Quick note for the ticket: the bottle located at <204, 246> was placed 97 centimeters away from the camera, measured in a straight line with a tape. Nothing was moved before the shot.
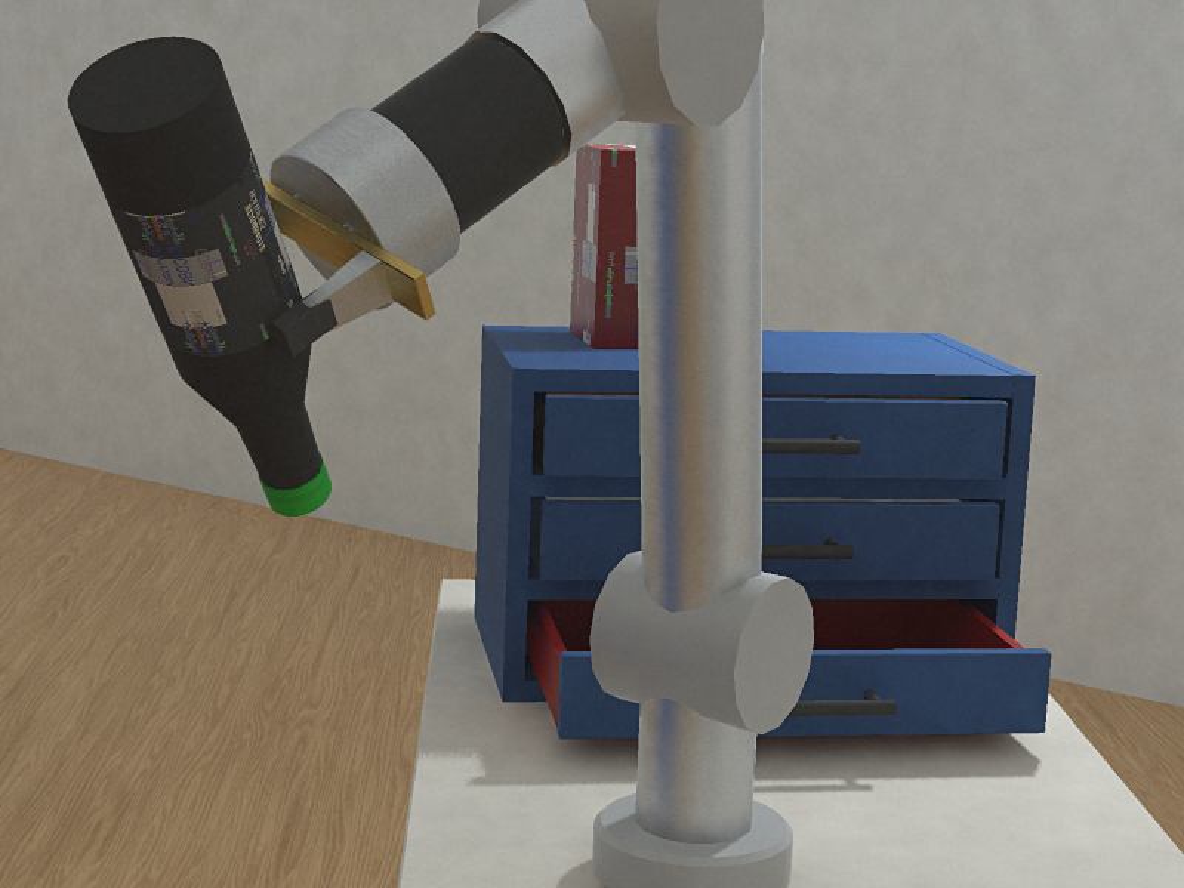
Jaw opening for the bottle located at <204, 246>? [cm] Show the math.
Depth = 97.0 cm (from the question)
Endpoints: (150, 306), (286, 251)
Apparent size = sqrt((286 - 150)^2 + (306 - 251)^2) = 147 px
Focal length ≈ 2040 px
Physical size = depth * apparent size / focal length = 97.0 * 147 / 2040 = 7.0 cm
